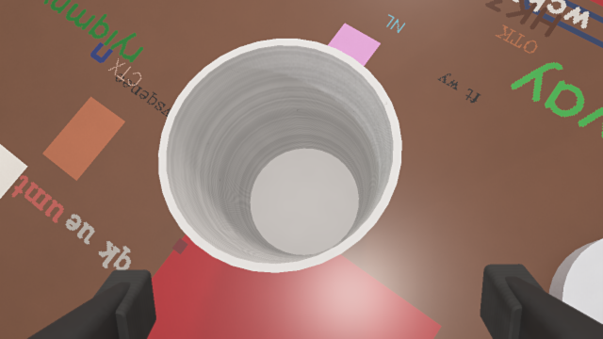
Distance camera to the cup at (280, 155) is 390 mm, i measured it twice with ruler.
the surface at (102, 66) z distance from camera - 438 mm
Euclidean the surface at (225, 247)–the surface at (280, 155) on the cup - 133 mm
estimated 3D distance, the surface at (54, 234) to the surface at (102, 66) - 145 mm
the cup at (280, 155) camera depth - 390 mm
